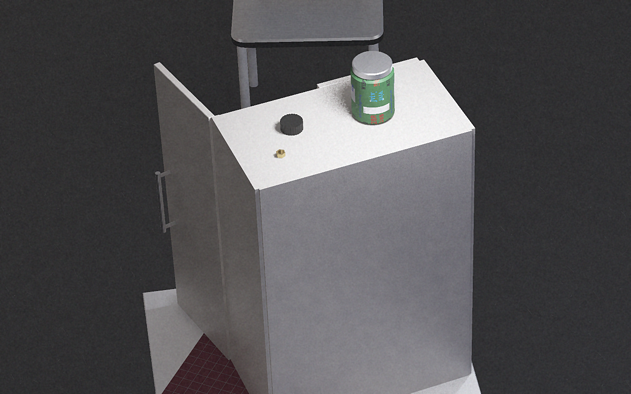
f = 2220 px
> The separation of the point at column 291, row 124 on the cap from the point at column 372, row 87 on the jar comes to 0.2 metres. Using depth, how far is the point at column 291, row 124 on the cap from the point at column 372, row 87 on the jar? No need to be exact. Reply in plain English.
It comes to 0.2 metres.
